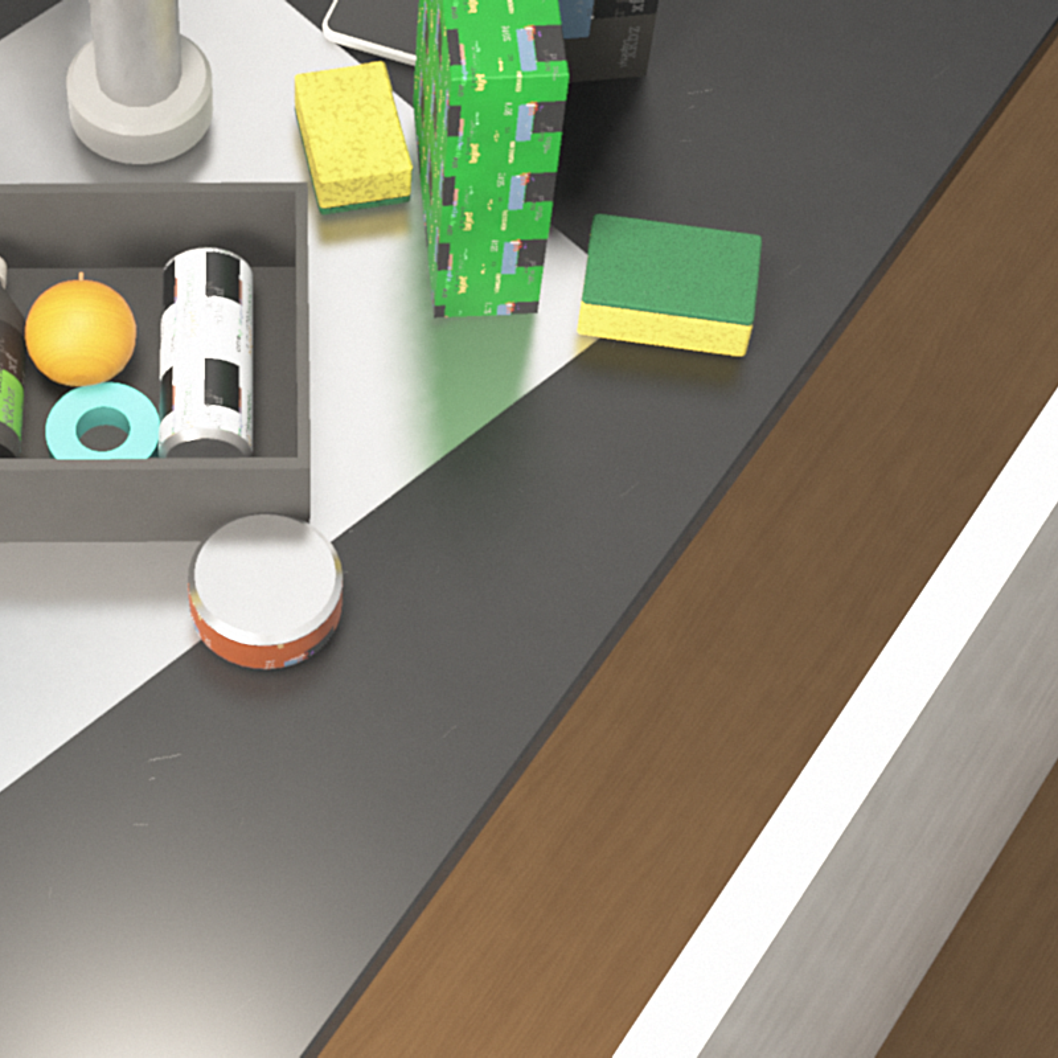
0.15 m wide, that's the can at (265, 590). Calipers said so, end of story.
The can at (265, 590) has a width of 0.15 m.
